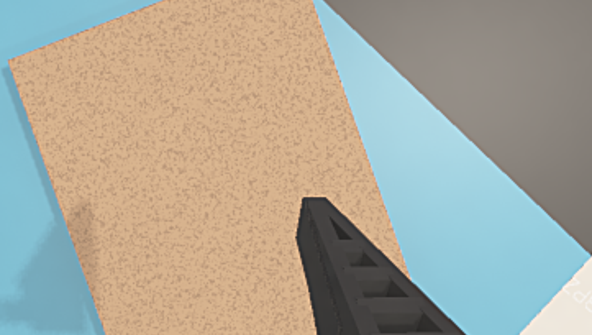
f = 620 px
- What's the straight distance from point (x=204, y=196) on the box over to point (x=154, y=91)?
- Around 60 millimetres
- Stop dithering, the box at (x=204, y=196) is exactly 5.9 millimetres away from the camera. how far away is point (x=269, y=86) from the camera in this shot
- Around 322 millimetres
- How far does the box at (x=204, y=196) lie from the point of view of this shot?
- About 320 millimetres, going by the photo. Is 5.9 millimetres a typo?
